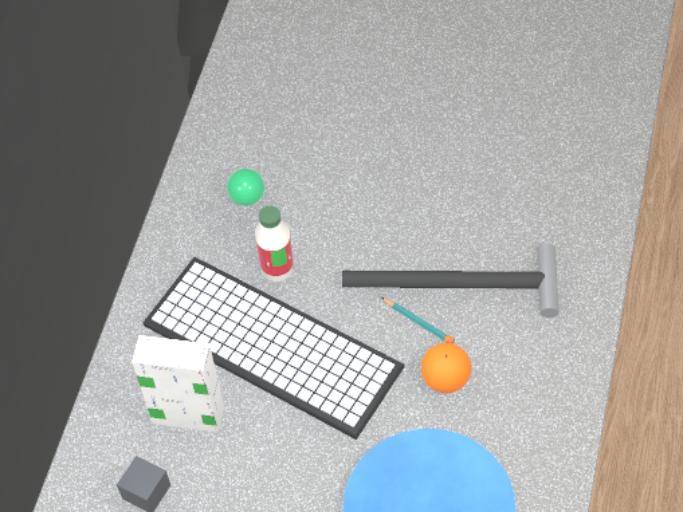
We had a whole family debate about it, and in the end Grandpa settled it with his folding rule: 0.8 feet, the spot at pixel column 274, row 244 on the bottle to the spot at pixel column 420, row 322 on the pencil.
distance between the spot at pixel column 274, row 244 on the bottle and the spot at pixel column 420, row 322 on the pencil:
0.8 feet
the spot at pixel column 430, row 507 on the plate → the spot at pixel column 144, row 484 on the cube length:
1.3 feet
